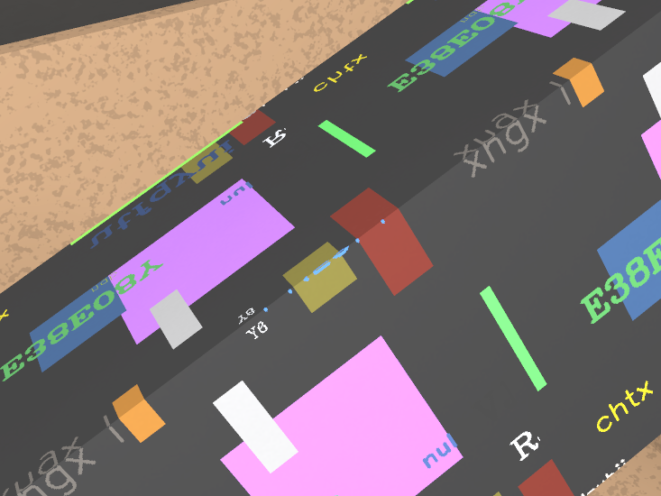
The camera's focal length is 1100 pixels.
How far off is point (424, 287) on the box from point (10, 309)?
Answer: About 9.2 cm.
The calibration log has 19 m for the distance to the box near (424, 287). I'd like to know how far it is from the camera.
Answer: Roughly 18.7 cm. The 19 m figure must have the wrong number or unit.
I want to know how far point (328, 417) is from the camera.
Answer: About 18.8 cm.
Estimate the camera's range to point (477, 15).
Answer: About 22.5 cm.
